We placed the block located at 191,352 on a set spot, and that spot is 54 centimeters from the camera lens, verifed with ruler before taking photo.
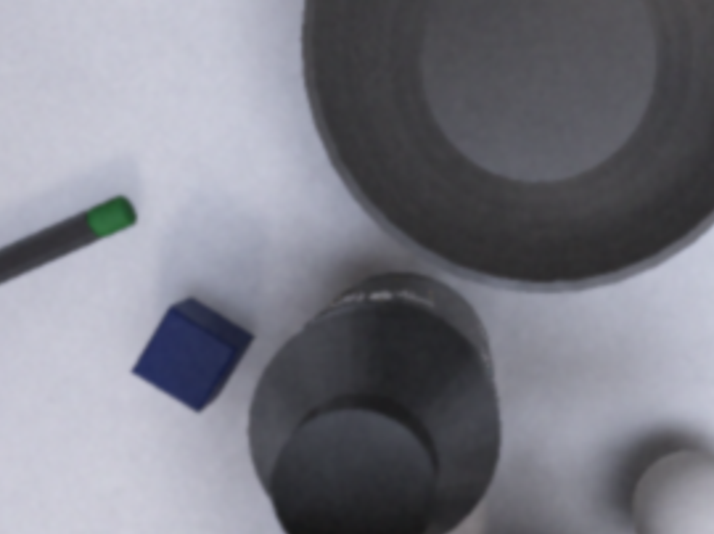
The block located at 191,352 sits 54 centimeters from the camera.
